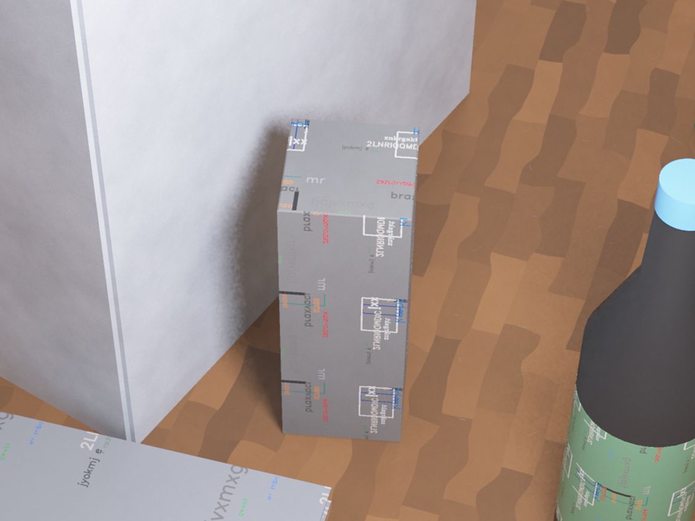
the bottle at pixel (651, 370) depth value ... 88.4 centimetres.
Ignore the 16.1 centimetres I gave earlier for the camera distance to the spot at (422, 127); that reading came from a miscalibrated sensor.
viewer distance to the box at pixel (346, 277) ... 100.1 centimetres.
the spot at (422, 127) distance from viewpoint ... 127.7 centimetres.
